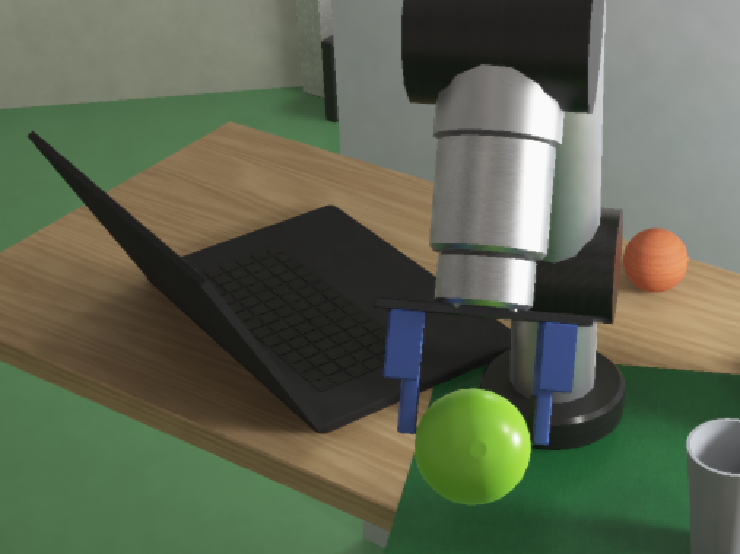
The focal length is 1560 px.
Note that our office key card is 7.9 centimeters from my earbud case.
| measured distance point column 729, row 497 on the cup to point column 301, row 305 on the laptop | 55.5 centimeters. |
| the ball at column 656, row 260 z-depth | 157.2 centimeters. |
